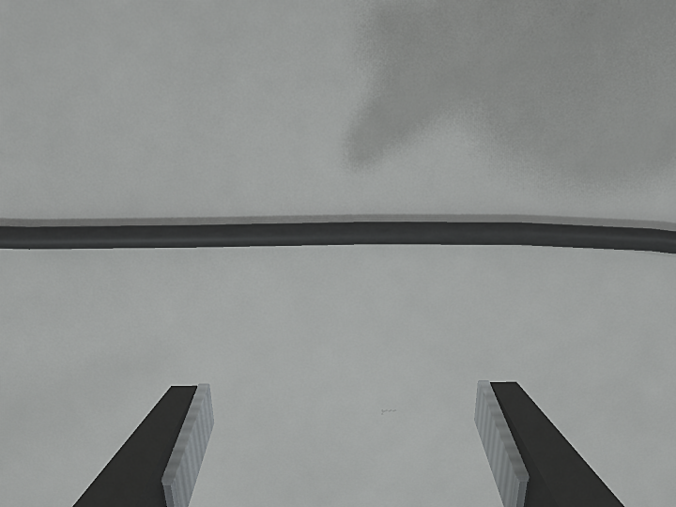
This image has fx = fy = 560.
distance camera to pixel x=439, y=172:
0.16 m
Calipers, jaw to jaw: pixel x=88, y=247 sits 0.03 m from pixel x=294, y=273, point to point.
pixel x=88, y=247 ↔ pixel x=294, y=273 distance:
0.03 m
